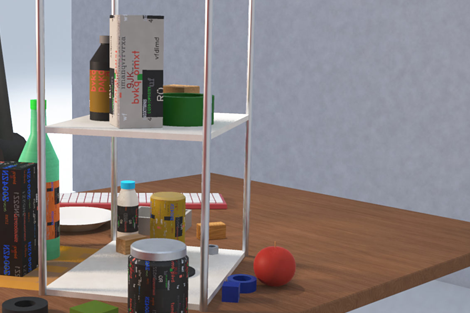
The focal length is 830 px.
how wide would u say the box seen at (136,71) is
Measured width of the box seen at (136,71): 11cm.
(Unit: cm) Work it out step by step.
True size = 11.0 cm (given)
So the width is 11.0 cm.
